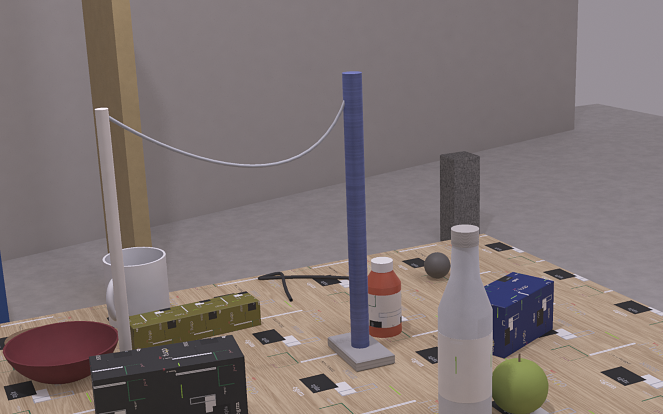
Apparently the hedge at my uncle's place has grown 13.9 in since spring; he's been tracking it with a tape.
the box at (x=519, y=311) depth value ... 49.7 in
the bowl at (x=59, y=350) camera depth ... 51.1 in
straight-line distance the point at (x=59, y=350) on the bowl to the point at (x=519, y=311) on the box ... 24.4 in
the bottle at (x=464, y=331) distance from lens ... 40.5 in
